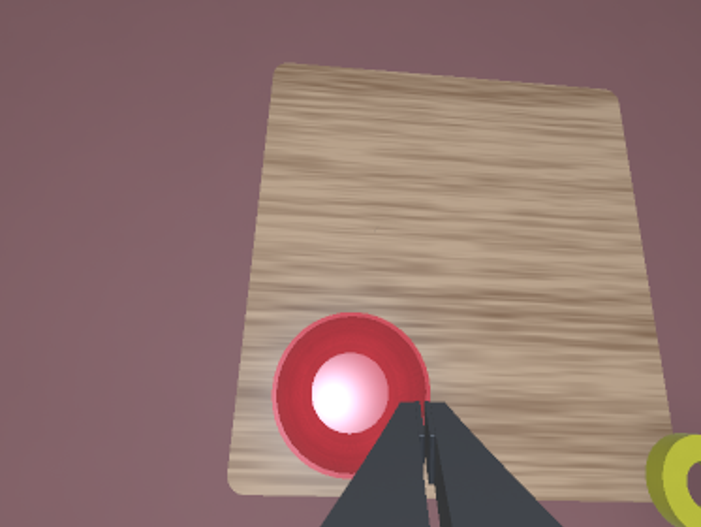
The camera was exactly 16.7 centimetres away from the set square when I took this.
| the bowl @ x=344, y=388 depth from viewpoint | 34.8 centimetres |
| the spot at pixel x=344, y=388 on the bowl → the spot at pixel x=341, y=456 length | 4.5 centimetres |
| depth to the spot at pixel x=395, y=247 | 38.4 centimetres |
